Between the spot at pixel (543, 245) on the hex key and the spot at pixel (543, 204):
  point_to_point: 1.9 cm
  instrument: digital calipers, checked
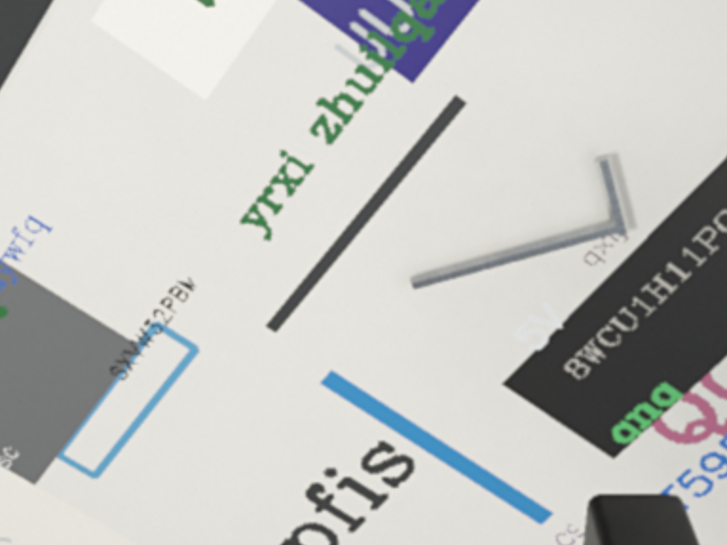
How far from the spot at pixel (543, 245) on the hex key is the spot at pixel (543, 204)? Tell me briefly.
It comes to 1.9 cm.
